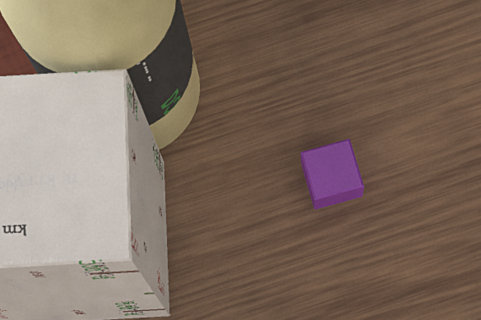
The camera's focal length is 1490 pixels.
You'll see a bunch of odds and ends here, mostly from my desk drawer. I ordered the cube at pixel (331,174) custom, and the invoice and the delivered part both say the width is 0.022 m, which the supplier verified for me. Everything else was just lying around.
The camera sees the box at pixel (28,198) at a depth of 0.487 m.
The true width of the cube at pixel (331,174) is 0.022 m.
